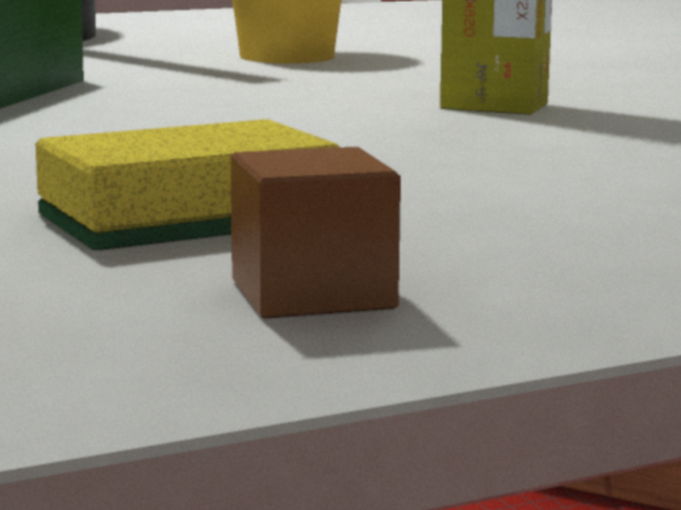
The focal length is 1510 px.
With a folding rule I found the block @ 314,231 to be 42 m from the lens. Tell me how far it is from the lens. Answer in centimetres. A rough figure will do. That 42 m doesn't fit this picture. I'd estimate 42 centimeters.
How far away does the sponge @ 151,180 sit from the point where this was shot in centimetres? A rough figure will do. 50 centimeters
